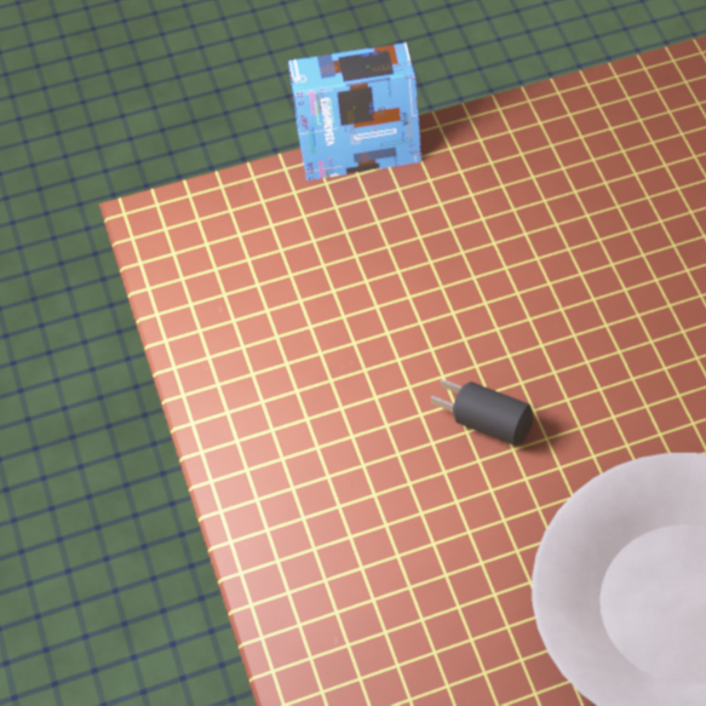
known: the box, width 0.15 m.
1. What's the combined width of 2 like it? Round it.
0.3 m
